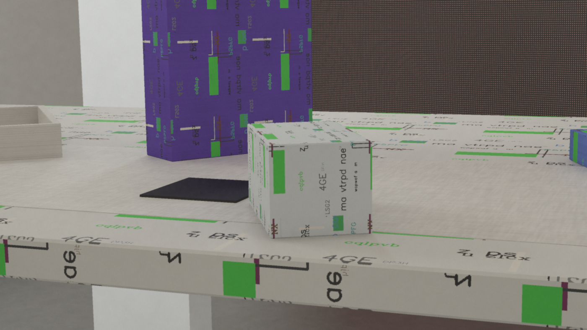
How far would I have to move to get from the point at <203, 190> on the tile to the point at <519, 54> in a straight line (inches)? 147.9
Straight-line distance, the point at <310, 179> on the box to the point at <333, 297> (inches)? 3.5
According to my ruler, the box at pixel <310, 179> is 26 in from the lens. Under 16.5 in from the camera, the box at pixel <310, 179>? No.
